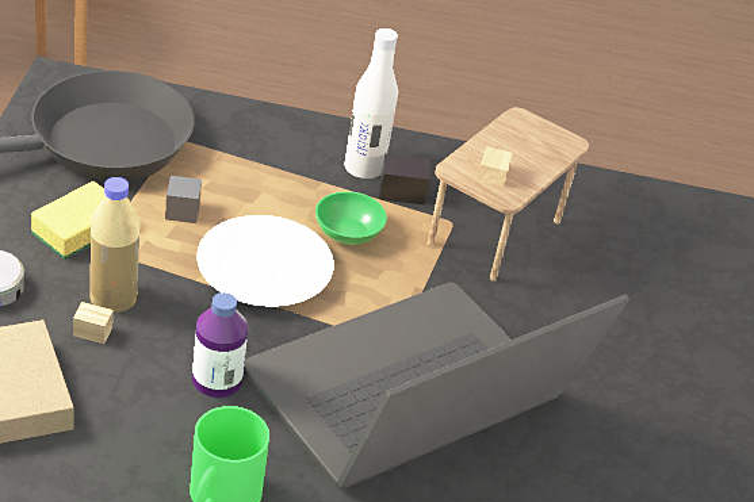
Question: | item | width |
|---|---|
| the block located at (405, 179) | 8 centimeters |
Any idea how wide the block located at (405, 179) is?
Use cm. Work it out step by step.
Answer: Physical span ≈ 8.0 cm, as given
So the width is 8.0 cm.
